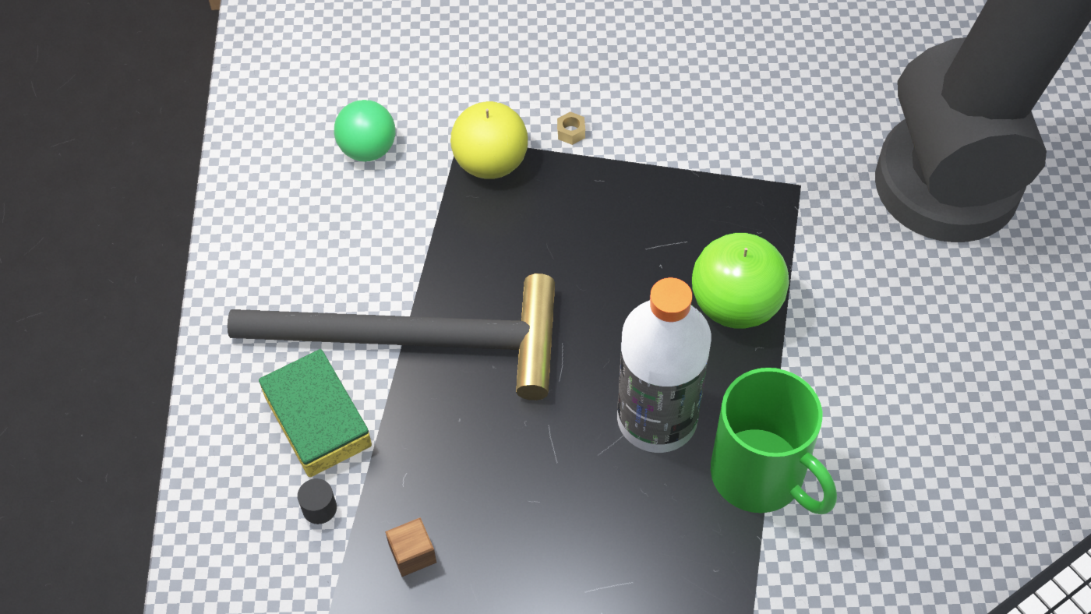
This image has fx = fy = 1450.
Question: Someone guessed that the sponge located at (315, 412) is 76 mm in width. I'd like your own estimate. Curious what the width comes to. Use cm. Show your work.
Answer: Distance from the camera ≈ 118.0 cm
Edge pixels: (283, 429), (348, 394)
Size in the image = √((348 − 283)² + (429 − 394)²) = 74 px
Real size = distance from the camera × size in the image ÷ focal length = 118.0 × 74 ÷ 1450 = 6.0 cm
